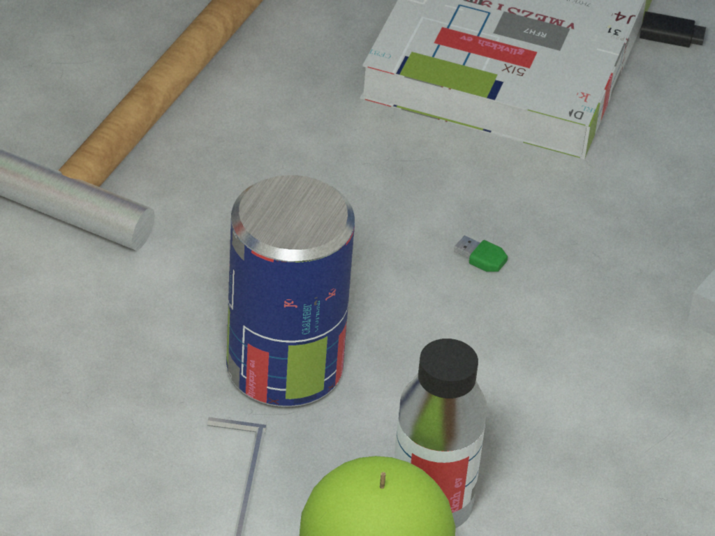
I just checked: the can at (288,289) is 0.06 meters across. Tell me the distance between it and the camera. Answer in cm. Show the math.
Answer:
Actual size = 6.0 cm, as given
Opposite edges: (228, 289), (348, 292)
Apparent size = √((348 − 228)² + (292 − 289)²) = 120 px
Focal length ≈ 2540 px
Depth = focal length × actual size ÷ apparent size = 2540 × 6.0 ÷ 120 = 127.0 cm
